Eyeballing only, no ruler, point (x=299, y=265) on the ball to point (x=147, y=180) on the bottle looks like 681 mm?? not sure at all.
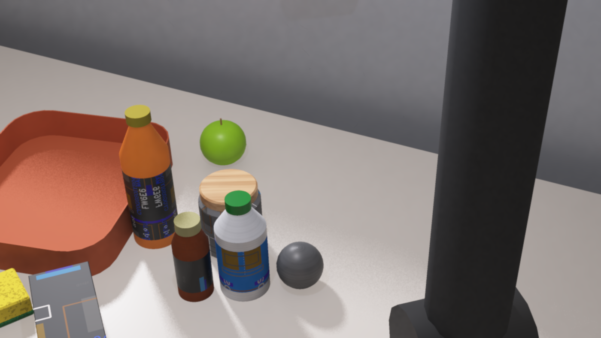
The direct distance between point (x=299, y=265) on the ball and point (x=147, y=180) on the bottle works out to 212 mm.
